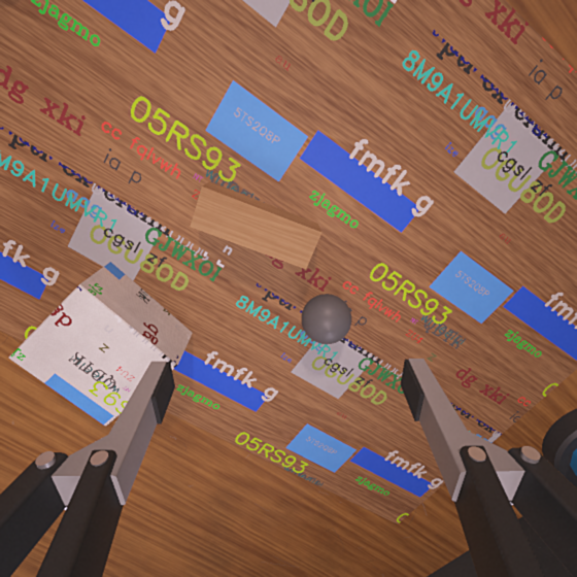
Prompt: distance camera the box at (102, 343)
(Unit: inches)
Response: 10.4

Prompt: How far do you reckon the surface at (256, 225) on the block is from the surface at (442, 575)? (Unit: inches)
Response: 22.2

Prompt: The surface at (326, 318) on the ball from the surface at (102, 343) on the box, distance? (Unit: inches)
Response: 6.4

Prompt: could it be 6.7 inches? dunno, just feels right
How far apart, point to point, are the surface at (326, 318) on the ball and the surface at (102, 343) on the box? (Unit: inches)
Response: 6.4

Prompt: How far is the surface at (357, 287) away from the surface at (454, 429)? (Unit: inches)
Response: 7.7

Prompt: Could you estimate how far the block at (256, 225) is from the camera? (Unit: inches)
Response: 10

